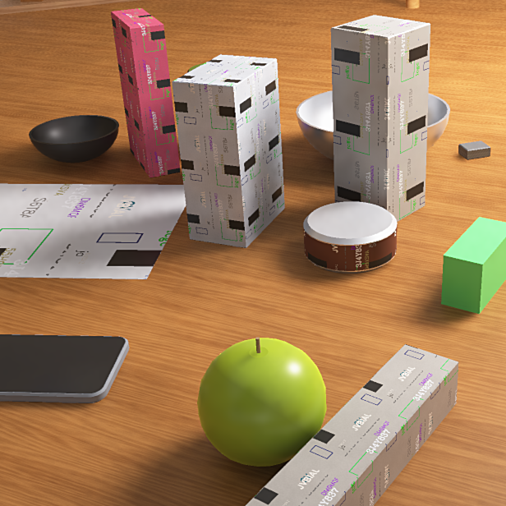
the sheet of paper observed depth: 32.9 inches
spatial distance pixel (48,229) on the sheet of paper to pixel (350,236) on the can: 12.5 inches
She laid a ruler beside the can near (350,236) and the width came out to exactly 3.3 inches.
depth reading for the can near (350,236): 29.3 inches
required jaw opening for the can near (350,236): 3.3 inches
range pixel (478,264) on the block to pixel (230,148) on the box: 9.9 inches
